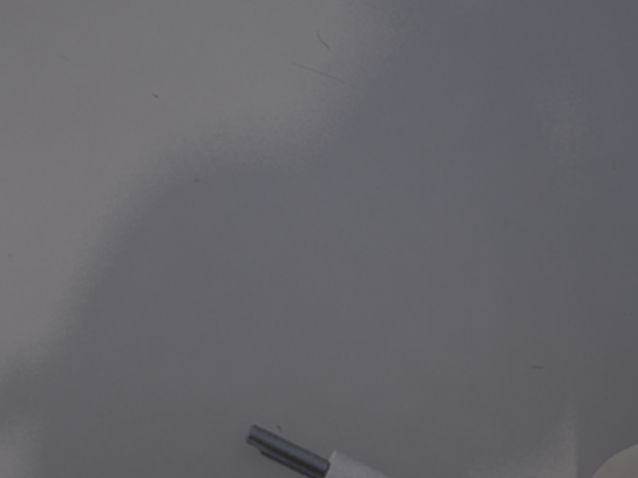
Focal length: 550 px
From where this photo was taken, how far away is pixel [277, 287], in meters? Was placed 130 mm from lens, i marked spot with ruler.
0.13
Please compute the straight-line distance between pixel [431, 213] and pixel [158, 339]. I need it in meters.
0.076
